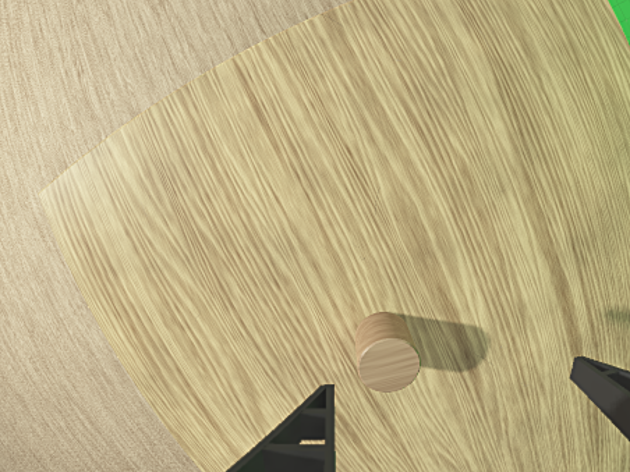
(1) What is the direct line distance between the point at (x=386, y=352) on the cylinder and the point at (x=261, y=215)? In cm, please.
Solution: about 11.9 cm
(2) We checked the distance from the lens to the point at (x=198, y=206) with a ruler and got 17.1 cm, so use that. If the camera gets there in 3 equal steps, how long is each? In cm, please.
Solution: 5.7 cm
